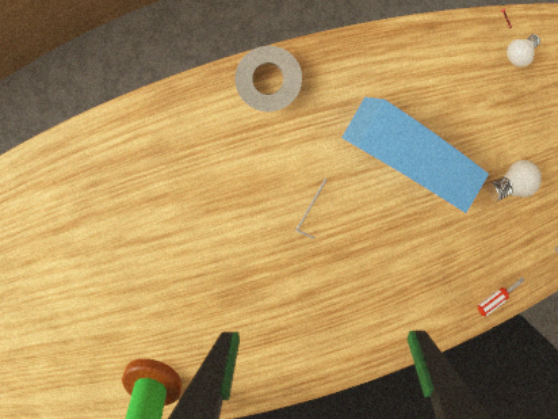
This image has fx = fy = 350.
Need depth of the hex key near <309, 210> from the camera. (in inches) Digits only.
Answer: 15
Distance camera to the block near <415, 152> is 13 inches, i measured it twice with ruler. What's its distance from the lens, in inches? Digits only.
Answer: 13
